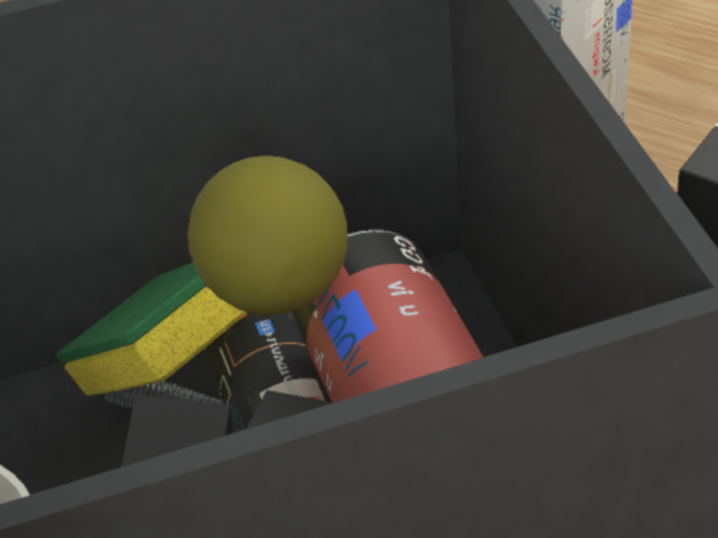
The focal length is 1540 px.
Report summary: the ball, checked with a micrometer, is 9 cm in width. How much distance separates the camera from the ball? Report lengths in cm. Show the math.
Physical size = 9.0 cm (your figure)
Edges: (189, 235), (346, 235)
Size in pixels = 346 - 189 = 157 px
Depth = focal length · physical size / size in pixels = 1540 · 9.0 / 157 = 88.3 cm
